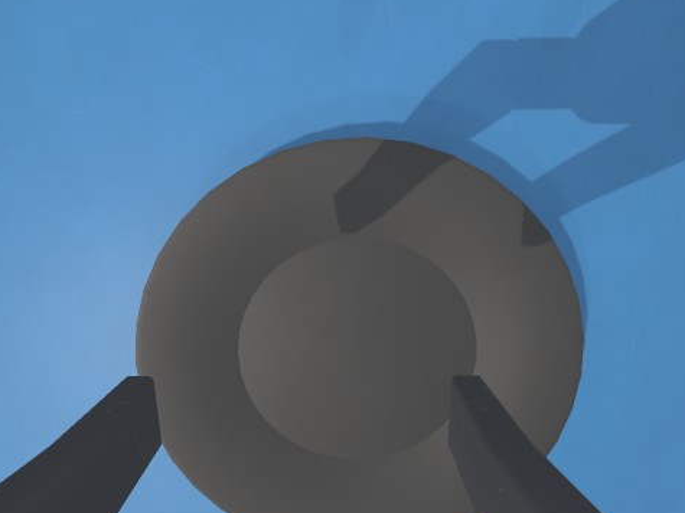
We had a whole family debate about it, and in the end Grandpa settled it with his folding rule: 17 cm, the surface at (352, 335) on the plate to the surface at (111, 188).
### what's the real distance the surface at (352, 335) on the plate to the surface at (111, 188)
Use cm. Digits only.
17

